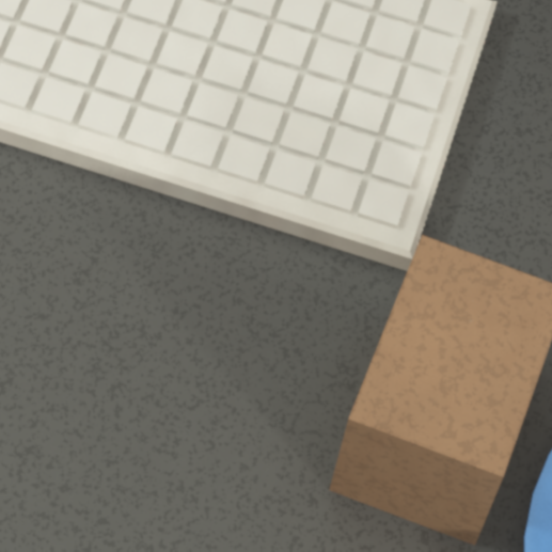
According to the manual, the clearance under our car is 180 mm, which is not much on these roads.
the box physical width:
57 mm.
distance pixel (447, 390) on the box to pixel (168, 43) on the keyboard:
204 mm.
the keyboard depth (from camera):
969 mm.
